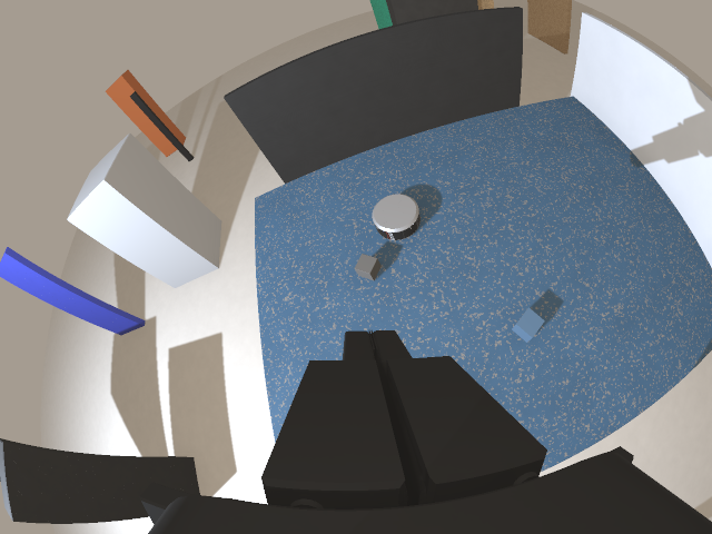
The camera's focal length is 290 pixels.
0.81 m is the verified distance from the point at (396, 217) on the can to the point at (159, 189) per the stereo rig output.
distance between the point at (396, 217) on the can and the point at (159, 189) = 0.81 m
